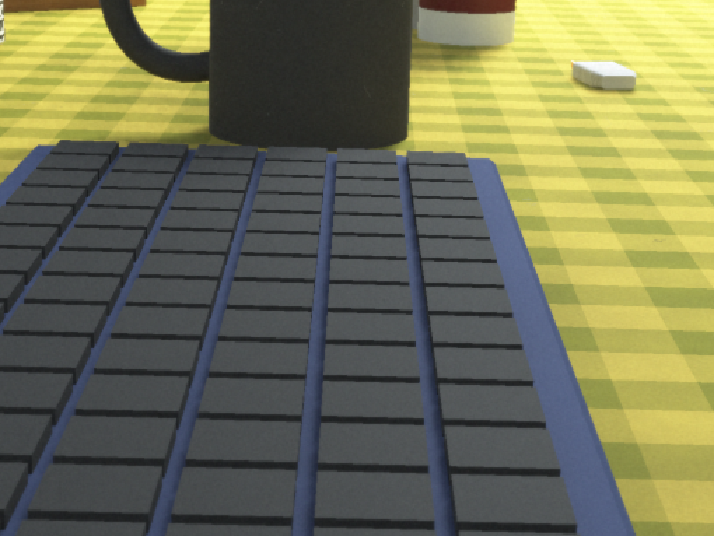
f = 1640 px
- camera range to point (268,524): 218 mm
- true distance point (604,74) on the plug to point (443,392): 419 mm
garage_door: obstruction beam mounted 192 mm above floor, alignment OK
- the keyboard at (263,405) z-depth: 258 mm
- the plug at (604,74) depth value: 664 mm
